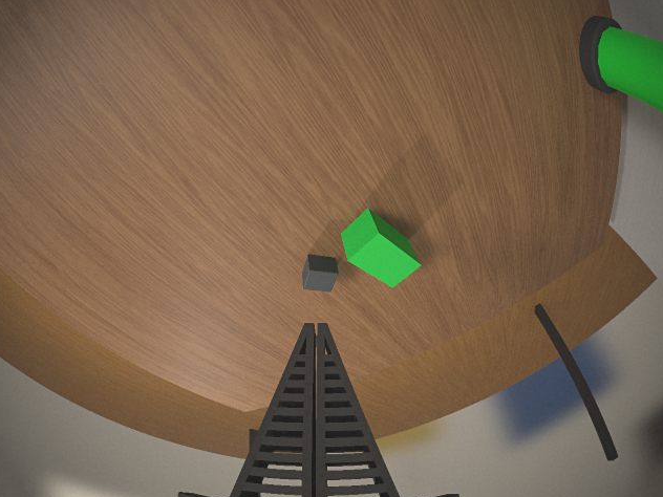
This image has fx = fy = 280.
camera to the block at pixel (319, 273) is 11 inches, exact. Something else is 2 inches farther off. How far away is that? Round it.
13 inches
